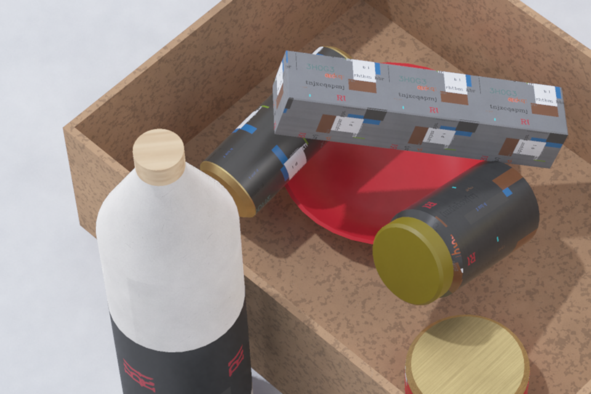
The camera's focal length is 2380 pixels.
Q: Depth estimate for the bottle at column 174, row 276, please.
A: 1.43 m or so.
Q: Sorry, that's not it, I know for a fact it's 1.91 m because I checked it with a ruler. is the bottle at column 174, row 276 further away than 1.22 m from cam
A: yes
